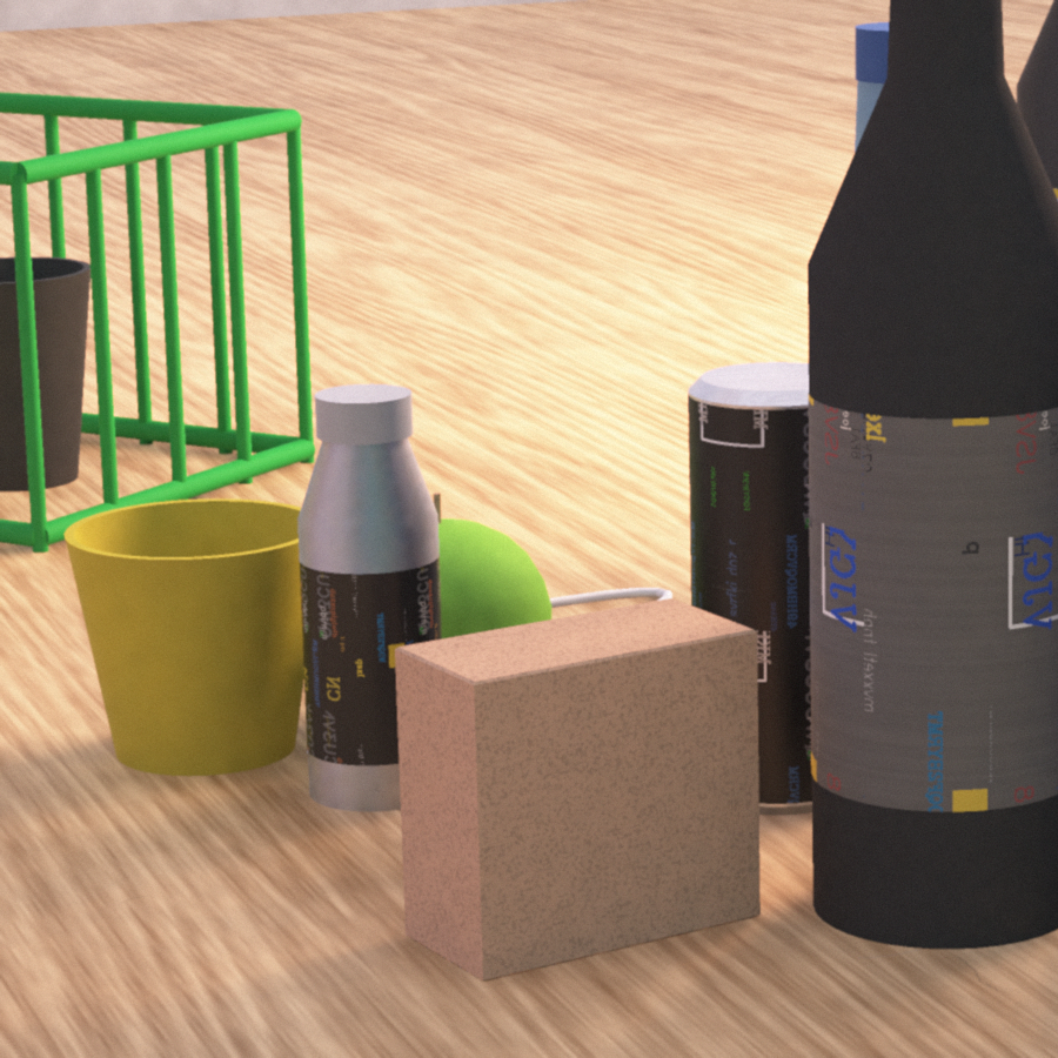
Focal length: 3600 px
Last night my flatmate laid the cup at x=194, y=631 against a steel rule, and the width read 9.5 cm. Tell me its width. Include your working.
True size ≈ 9.5 cm (as stated)
Answer: 9.5 cm
